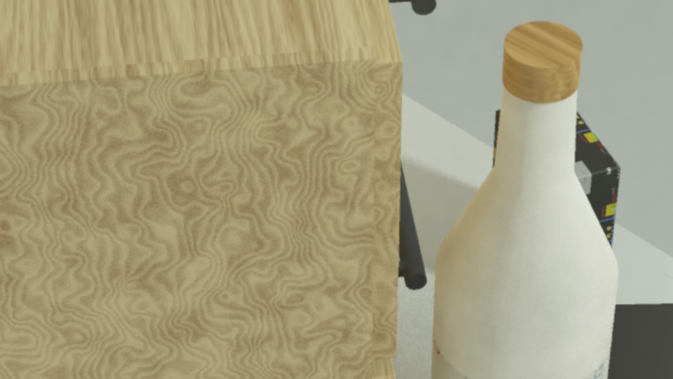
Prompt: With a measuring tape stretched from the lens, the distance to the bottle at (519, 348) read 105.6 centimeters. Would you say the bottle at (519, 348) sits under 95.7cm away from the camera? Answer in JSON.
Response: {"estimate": false}

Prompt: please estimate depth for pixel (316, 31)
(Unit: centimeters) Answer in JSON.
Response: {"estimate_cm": 94.2}

